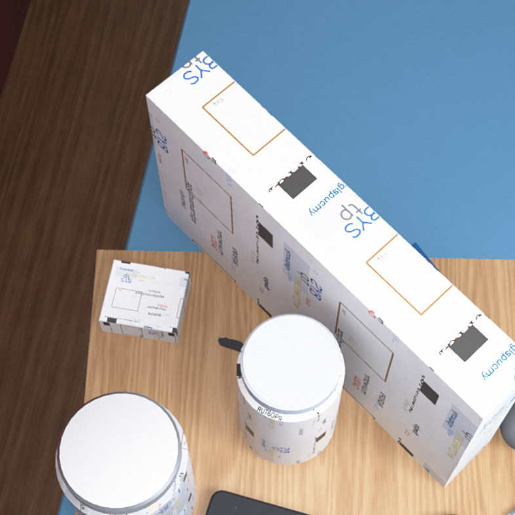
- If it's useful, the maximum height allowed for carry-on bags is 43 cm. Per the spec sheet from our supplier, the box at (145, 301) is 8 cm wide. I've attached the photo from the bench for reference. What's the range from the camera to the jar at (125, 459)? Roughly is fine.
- 108 cm.
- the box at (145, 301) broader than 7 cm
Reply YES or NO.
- YES
